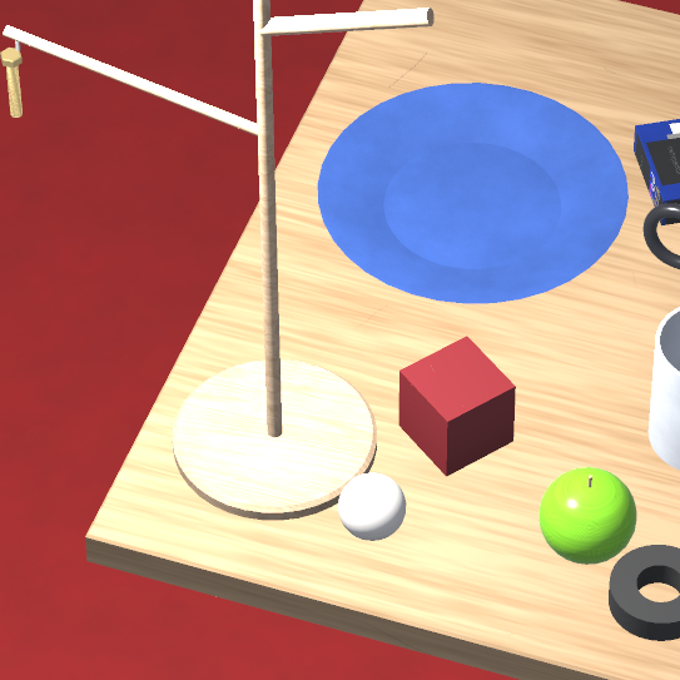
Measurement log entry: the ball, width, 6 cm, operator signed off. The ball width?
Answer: 6 cm.
